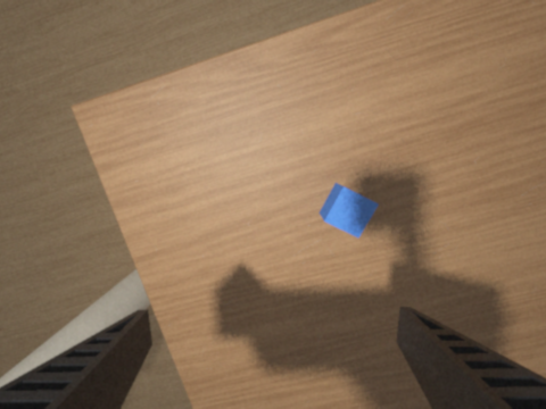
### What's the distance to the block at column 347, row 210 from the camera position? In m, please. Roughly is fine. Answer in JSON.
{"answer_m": 0.22}

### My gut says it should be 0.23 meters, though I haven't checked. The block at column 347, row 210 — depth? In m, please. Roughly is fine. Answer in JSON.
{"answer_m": 0.22}

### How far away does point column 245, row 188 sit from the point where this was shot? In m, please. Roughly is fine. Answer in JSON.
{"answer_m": 0.25}

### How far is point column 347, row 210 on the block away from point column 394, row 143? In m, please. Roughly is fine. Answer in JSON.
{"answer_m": 0.08}

